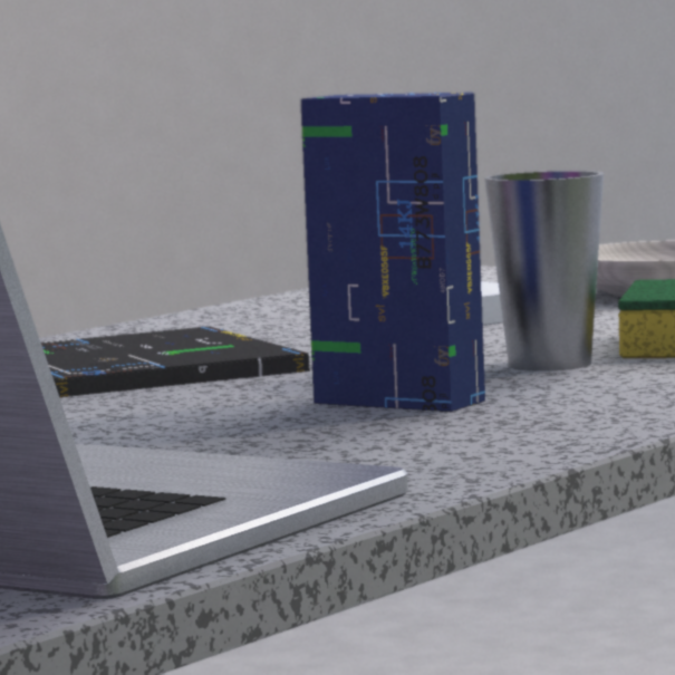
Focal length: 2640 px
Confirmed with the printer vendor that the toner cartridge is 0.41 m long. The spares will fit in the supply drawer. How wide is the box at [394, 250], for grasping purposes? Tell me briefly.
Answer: Width-wise, the box at [394, 250] comes in at 0.1 m.
